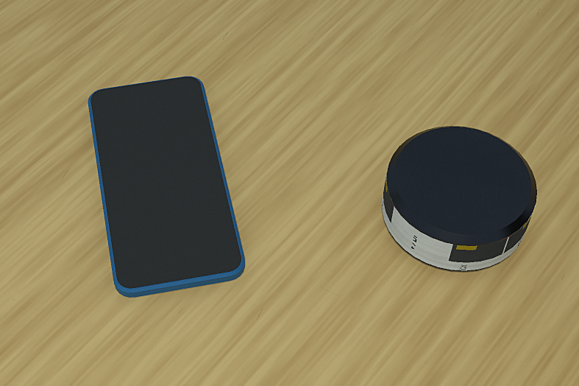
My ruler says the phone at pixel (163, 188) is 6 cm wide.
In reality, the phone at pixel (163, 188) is 6 cm wide.
